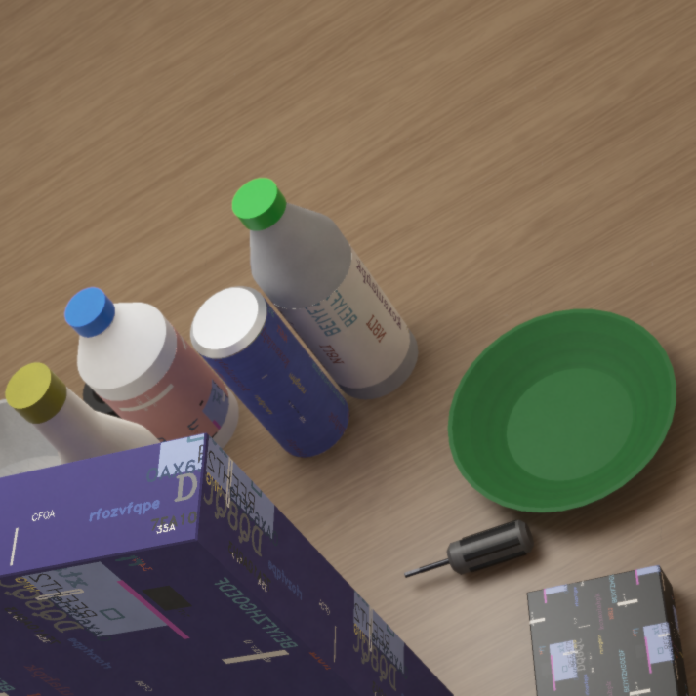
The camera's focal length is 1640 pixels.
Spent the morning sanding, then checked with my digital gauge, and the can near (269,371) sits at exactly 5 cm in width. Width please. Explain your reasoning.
Actual size ≈ 5.0 cm (your figure)
There's nothing to calculate: the width is 5.0 cm.
